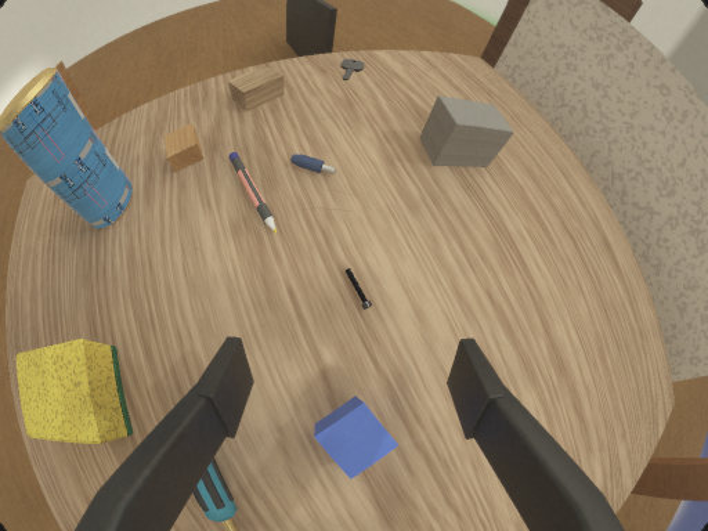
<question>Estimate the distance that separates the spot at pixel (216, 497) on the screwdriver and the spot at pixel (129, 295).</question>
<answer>around 144 mm</answer>
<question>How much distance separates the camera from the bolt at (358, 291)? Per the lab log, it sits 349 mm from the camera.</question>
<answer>349 mm</answer>
